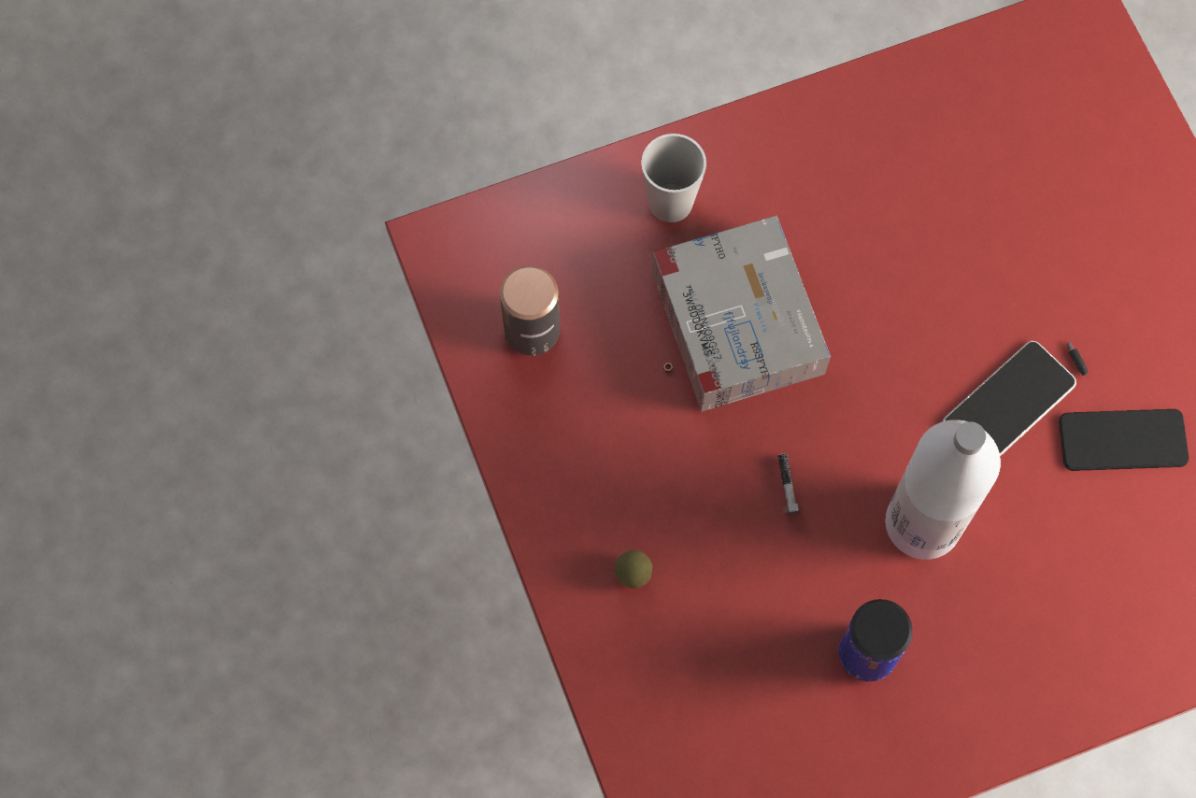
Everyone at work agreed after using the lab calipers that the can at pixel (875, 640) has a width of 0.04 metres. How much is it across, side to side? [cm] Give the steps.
Physical size ≈ 4.0 cm (given)
There's nothing to calculate: the width is 4.0 cm.
